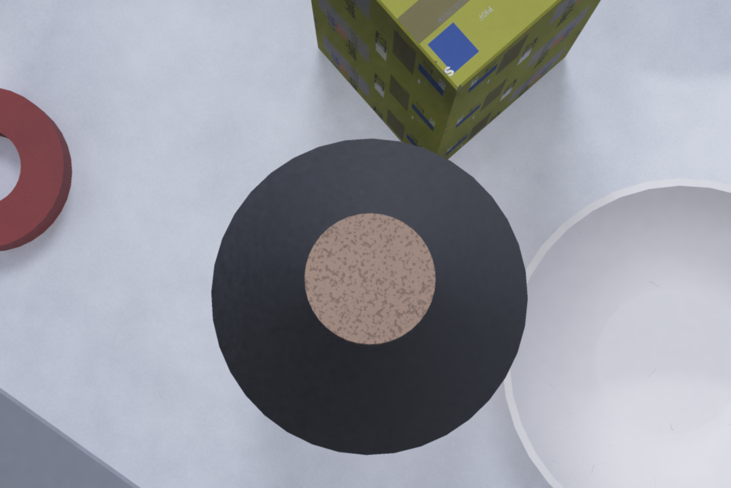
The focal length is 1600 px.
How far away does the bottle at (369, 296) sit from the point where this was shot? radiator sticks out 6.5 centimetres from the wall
36.5 centimetres
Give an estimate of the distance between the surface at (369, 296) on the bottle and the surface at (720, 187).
31 centimetres
